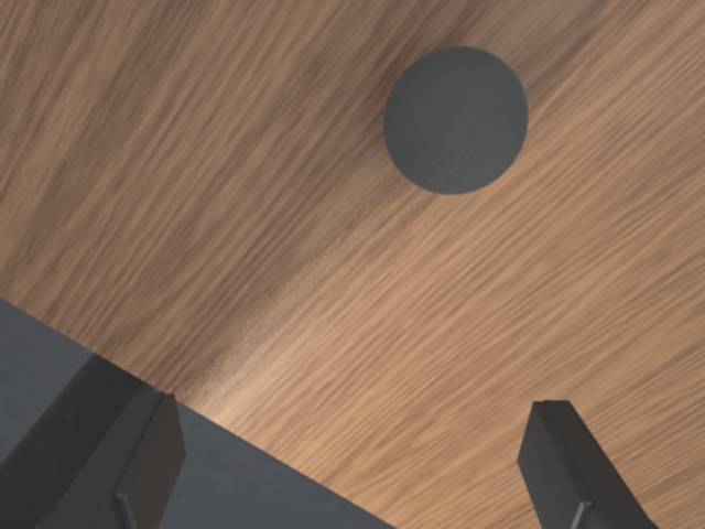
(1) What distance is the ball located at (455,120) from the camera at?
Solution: 6.2 in, roughly.
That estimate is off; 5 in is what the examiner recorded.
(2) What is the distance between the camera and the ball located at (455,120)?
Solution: Using the given value, 5 in.
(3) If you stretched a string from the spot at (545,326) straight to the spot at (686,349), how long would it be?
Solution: It comes to 2.7 in.
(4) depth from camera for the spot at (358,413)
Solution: Depth: 9.4 in.
